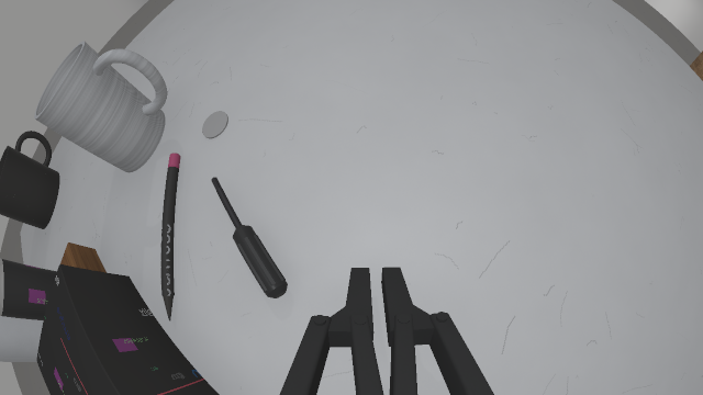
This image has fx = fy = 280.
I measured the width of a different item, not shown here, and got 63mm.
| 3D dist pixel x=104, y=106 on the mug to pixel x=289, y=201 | 159mm |
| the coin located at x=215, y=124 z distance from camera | 188mm |
